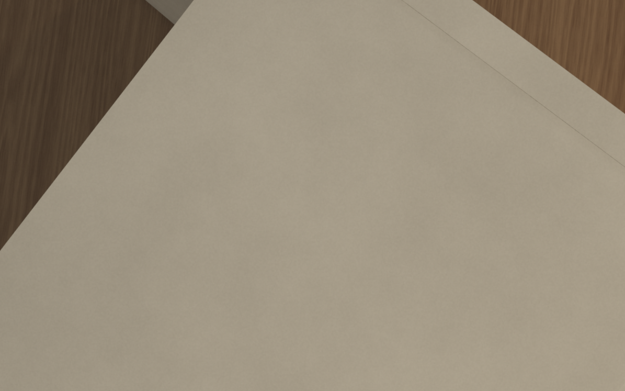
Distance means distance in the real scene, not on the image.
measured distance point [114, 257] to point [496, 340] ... 119 mm
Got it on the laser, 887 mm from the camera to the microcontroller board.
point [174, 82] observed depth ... 204 mm
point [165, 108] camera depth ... 204 mm
